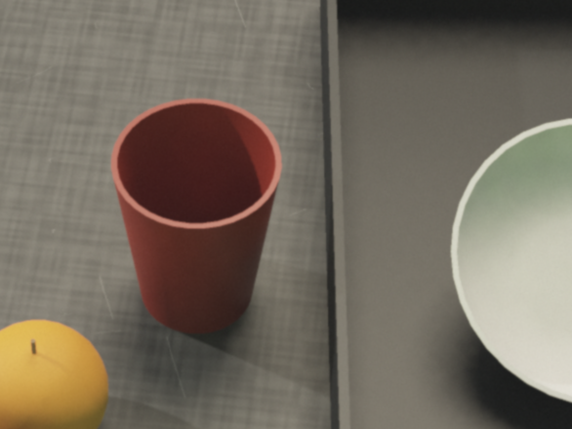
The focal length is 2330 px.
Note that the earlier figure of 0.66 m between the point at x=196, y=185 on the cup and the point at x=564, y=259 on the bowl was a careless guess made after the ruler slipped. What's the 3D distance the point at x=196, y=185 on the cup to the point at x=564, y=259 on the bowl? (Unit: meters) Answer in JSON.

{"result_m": 0.2}

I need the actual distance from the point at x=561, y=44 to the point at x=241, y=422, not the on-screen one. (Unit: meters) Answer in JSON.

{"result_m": 0.34}

